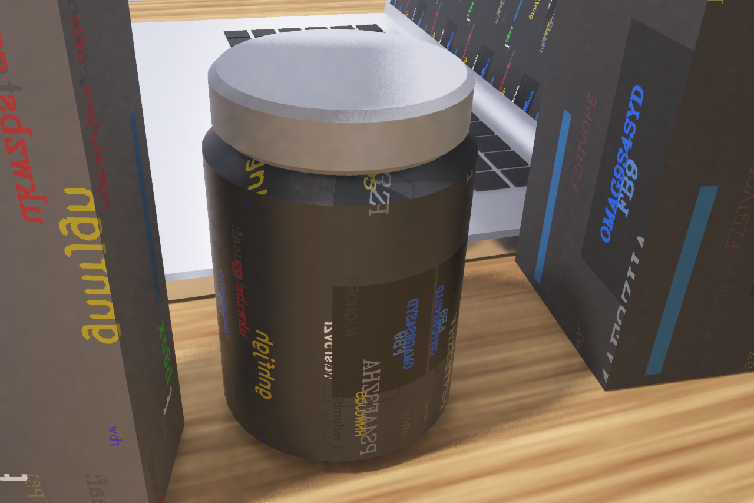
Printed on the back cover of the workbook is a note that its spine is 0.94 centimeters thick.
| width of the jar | 6.4 centimeters |
